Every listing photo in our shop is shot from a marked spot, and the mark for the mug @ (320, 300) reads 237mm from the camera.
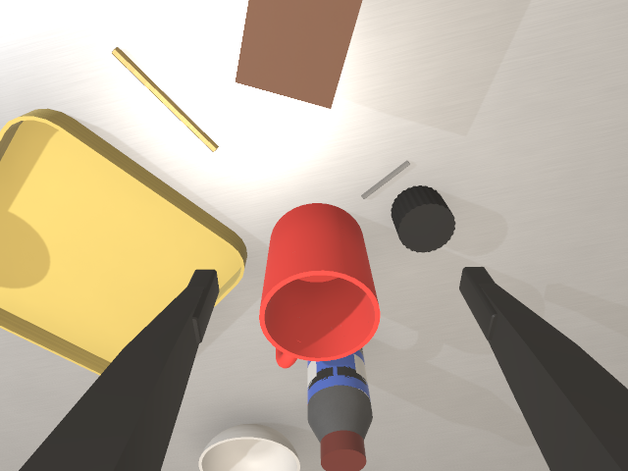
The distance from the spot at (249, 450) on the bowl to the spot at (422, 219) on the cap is 260mm.
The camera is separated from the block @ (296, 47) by 148mm.
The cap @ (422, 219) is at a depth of 208mm.
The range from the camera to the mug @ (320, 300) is 237mm.
